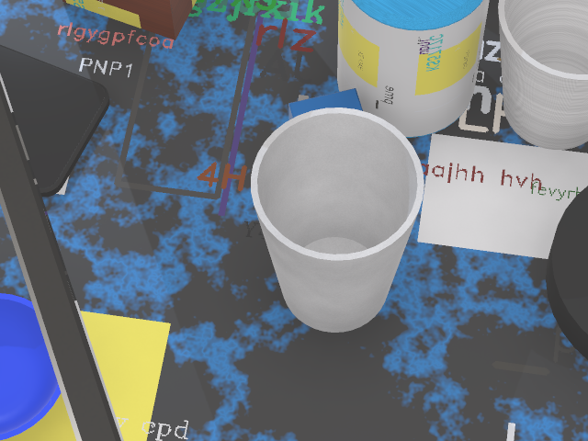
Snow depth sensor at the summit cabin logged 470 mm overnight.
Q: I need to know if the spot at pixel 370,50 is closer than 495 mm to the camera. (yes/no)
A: no
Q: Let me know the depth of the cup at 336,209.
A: ~789 mm
